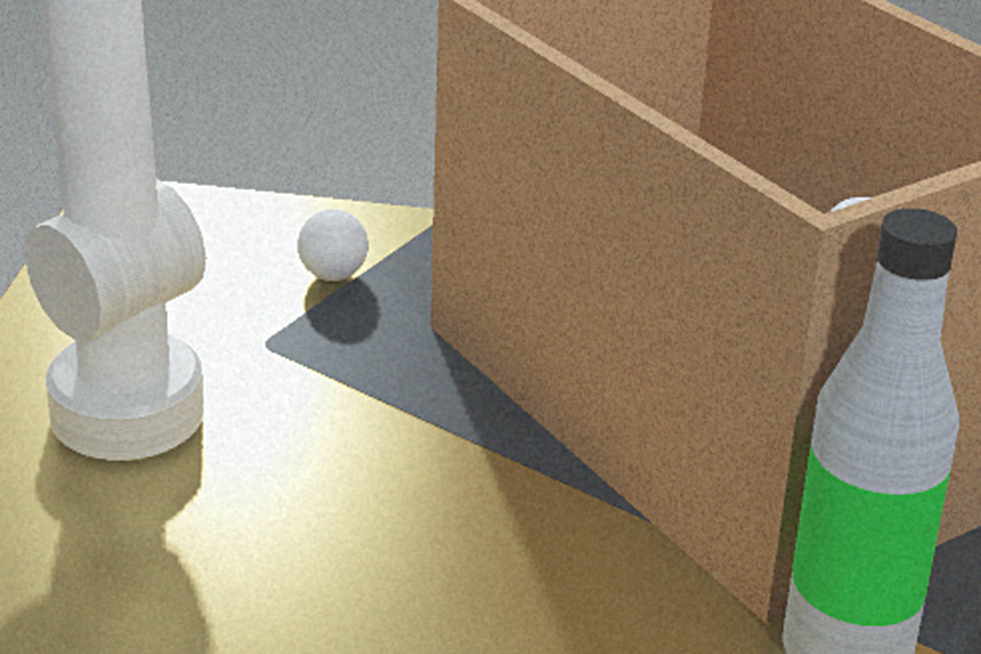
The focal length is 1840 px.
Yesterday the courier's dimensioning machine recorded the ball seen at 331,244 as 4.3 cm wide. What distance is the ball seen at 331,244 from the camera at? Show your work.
Physical size ~ 4.3 cm (as stated)
Opposite edges: (298, 245), (367, 245)
Size in pixels = 367 - 298 = 69 px
Depth = focal length * physical size / size in pixels = 1840 * 4.3 / 69 = 114.7 cm
